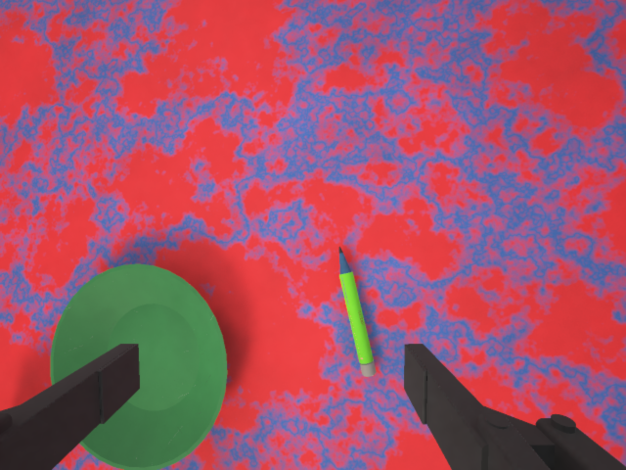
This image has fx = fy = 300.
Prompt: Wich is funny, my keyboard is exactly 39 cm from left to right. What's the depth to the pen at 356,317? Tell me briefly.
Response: Maybe 22.1 cm.

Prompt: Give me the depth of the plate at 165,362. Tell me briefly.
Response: The camera is 25.3 cm from the plate at 165,362.

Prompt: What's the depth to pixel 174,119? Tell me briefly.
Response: Estimated at 27.2 cm.

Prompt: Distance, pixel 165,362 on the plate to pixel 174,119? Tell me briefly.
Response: Somewhere around 21 cm.

